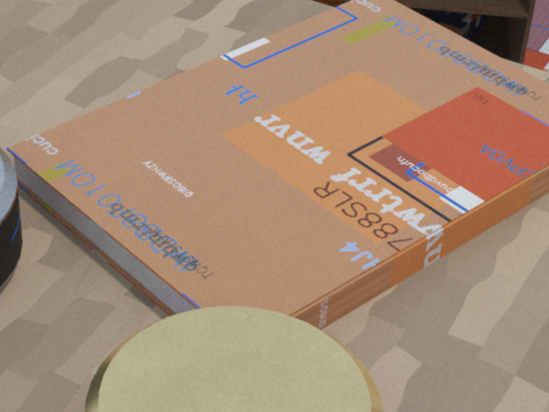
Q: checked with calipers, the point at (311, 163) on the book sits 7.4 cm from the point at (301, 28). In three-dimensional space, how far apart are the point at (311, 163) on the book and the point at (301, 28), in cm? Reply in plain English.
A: It comes to 7.4 cm.
